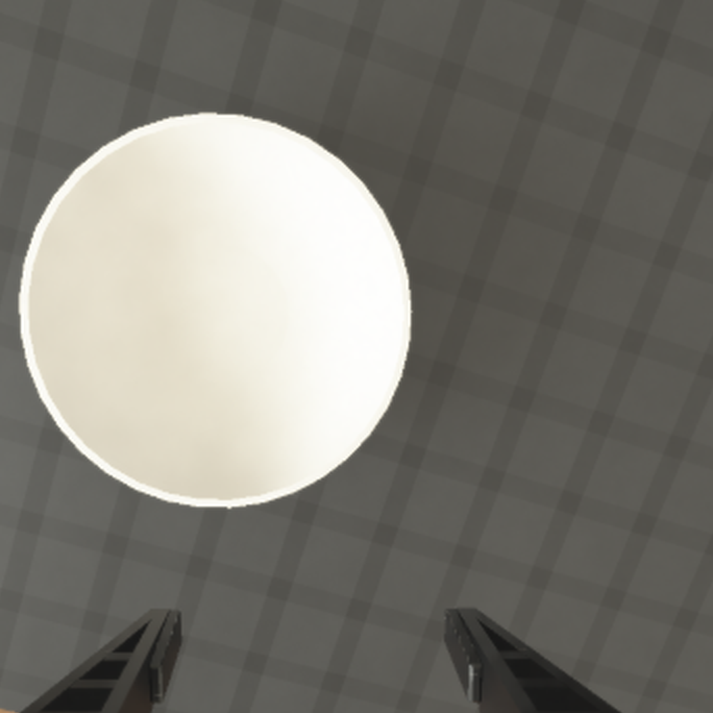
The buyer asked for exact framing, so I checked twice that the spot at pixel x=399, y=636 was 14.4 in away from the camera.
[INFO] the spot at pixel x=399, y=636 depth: 14.4 in
